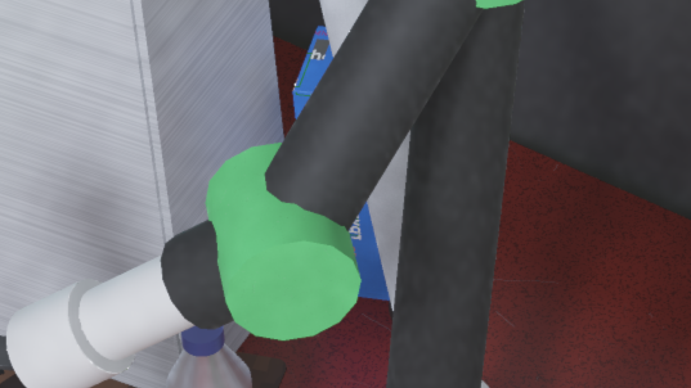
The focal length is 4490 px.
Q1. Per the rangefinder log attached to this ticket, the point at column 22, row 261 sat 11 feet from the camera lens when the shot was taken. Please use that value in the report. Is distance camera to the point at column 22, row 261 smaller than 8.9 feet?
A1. no

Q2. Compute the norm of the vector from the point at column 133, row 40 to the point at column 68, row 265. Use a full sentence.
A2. From the point at column 133, row 40 to the point at column 68, row 265 it is 0.9 feet.

